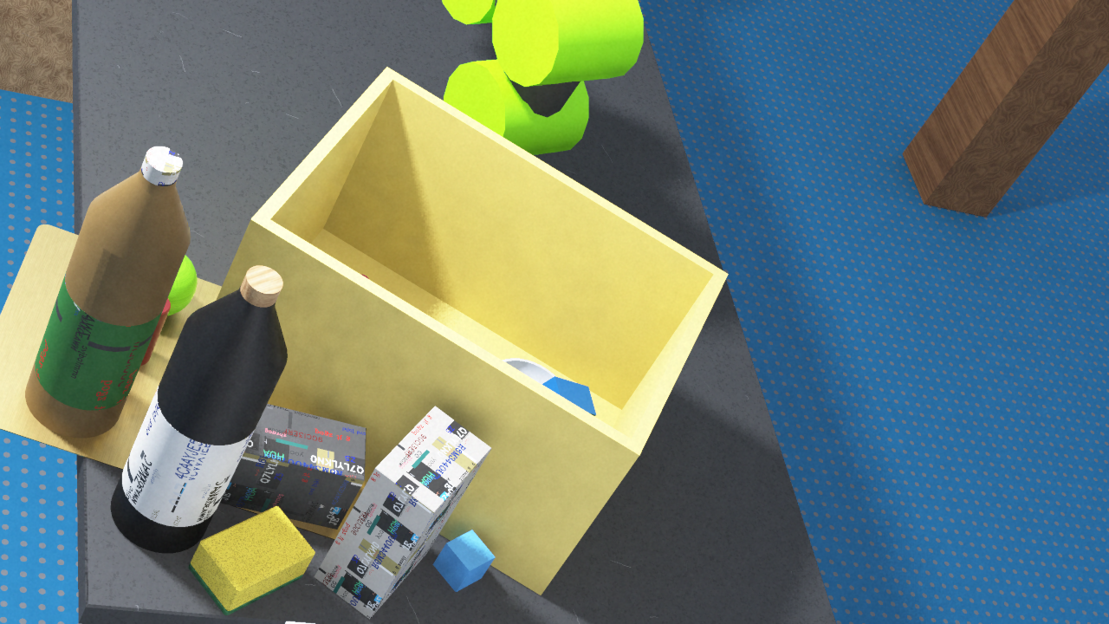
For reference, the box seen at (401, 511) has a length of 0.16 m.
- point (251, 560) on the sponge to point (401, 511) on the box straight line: 0.12 m
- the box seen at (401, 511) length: 0.16 m
